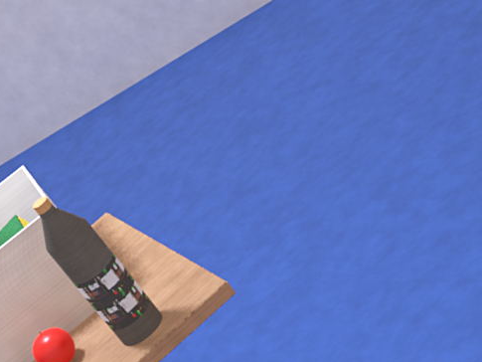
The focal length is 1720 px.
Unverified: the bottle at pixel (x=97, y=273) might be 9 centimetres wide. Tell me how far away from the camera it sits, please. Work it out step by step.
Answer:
Actual size ≈ 8.5 cm
Edges: (74, 284), (111, 253)
Apparent size = √((111 − 74)² + (284 − 253)²) = 48 px
Depth = focal length × actual size ÷ apparent size = 1720 × 8.5 ÷ 48 = 304.6 cm
